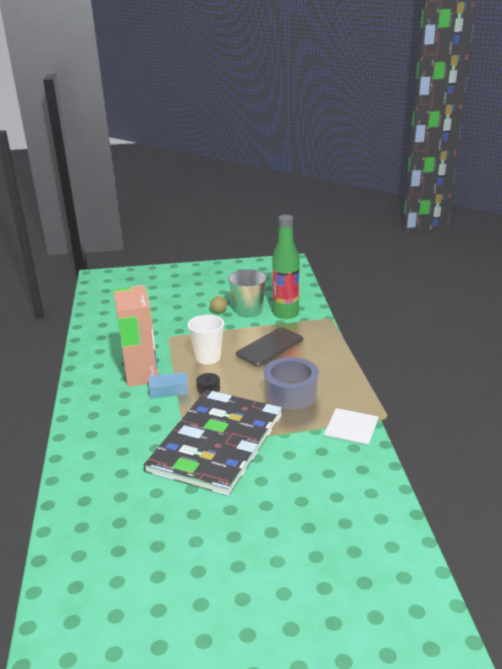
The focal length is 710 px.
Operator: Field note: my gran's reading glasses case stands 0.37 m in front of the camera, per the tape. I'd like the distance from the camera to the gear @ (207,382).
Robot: 1.35 m
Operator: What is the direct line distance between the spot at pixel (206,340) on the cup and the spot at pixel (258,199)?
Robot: 3.214 m
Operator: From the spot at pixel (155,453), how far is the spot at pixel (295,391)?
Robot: 0.276 m
